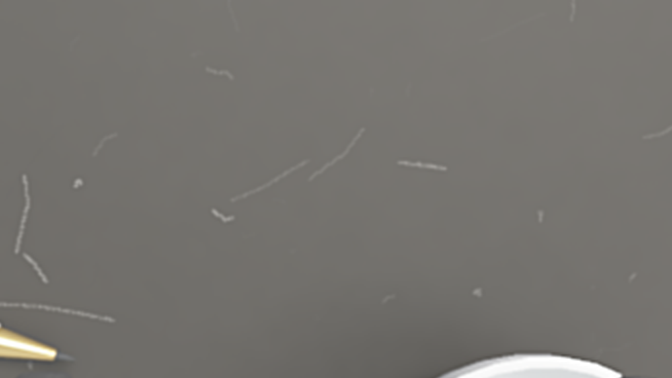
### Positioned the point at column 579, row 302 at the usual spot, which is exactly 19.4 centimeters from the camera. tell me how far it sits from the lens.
According to the information above, 19.4 centimeters.

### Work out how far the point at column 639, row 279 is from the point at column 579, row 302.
Straight line: 2.2 centimeters.

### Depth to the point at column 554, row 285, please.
19.1 centimeters.

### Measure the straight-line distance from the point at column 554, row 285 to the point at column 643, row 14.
I get 8.2 centimeters.

